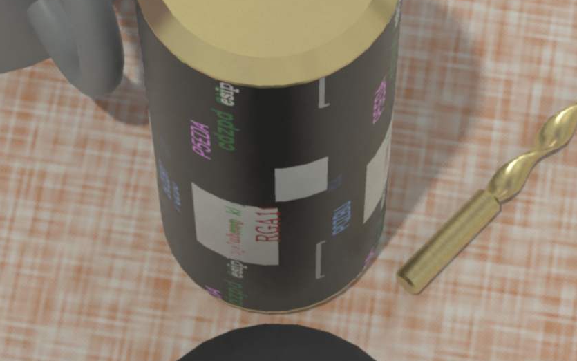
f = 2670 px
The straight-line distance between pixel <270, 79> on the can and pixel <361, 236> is 4 inches.
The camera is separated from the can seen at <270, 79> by 20 inches.
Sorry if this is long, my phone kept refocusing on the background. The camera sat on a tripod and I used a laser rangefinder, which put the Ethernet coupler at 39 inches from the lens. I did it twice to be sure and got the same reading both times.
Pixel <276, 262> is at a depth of 23 inches.
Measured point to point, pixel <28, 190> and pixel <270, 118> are 5 inches apart.
